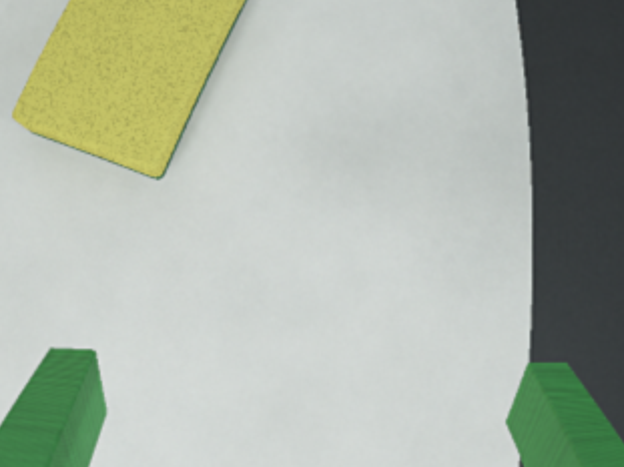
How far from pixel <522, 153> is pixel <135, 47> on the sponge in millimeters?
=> 175 mm
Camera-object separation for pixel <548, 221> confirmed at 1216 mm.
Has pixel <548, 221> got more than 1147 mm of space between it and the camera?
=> yes
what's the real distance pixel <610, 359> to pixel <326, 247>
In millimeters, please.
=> 1255 mm
